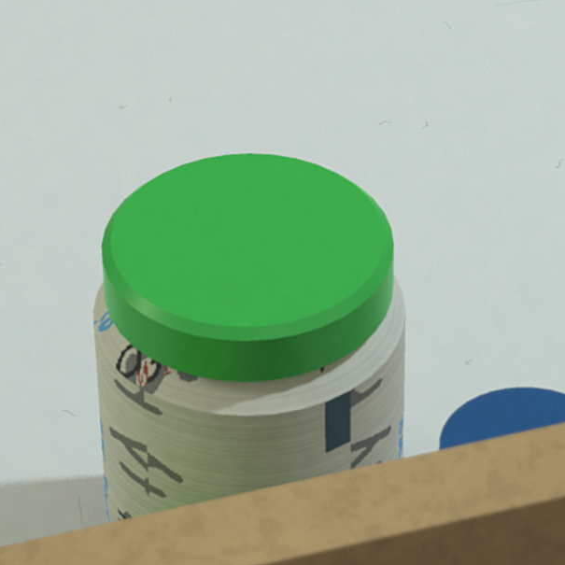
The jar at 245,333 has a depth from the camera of 26.1 inches.
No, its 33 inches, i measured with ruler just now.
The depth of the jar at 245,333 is 33 inches.
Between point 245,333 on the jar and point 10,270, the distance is 8.8 inches.
